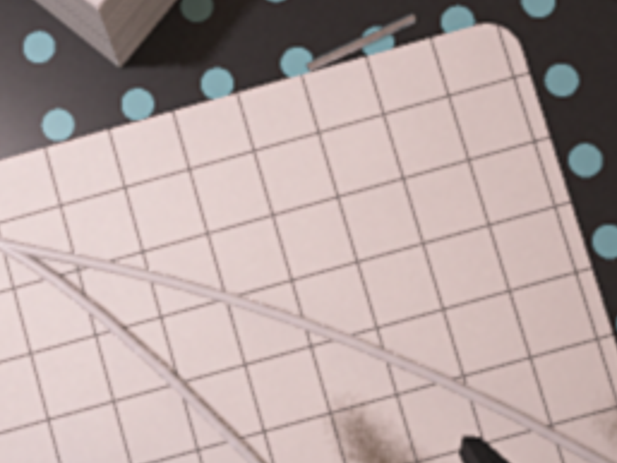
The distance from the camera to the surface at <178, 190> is 31.8 centimetres.
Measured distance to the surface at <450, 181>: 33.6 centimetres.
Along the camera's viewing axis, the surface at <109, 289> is 31.2 centimetres out.
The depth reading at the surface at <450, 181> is 33.6 centimetres.
